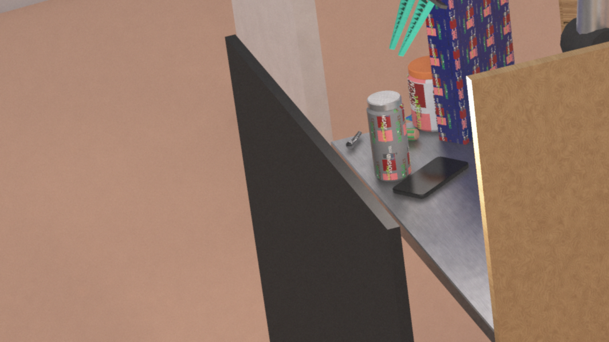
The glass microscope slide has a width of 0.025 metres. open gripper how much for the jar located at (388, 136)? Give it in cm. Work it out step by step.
Depth: about 468.9 cm
Endpoints: (370, 138), (407, 133)
Size in the image = sqrt((407 - 370)^2 + (138 - 133)^2) = 37 px
Focal length: about 2660 px
True size = depth * size in the image / focal length = 468.9 * 37 / 2660 = 6.5 cm
